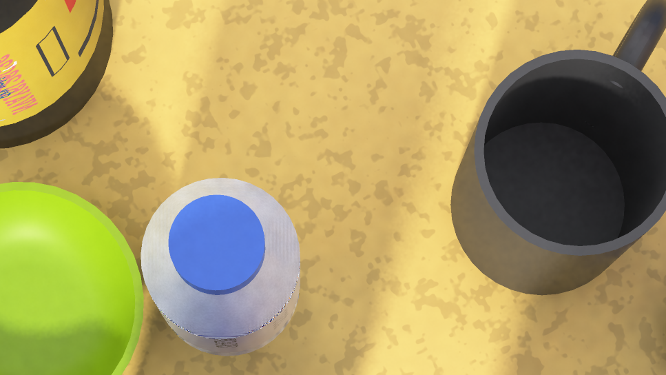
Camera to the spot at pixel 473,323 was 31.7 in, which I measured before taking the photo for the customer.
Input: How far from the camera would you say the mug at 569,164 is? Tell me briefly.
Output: 31.9 in.
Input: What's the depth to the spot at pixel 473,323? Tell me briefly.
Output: It's 31.7 in away.
